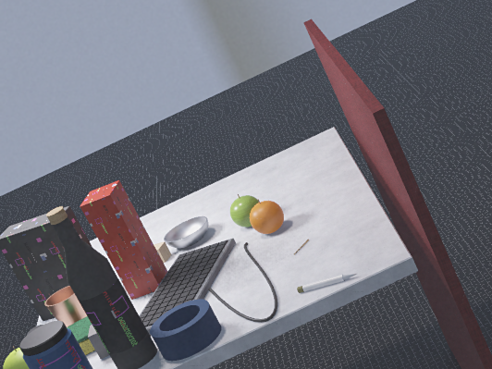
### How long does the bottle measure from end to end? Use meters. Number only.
0.3

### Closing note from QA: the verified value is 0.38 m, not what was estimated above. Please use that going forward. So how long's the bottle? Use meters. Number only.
0.38

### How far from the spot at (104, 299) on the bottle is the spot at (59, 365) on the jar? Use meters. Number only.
0.16

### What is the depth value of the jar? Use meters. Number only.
2.33

